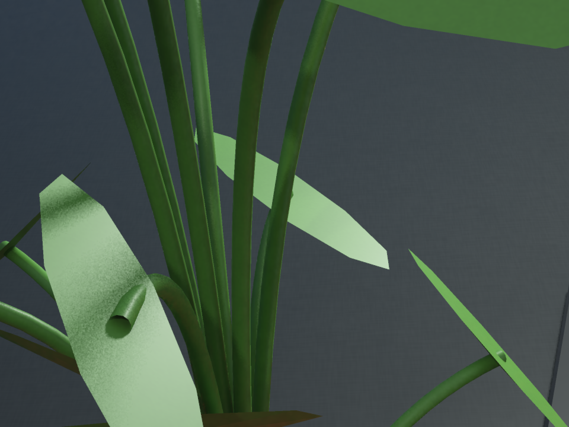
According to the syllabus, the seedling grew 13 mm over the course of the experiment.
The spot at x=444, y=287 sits 397 mm from the camera.
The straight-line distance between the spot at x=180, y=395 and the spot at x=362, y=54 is 1057 mm.
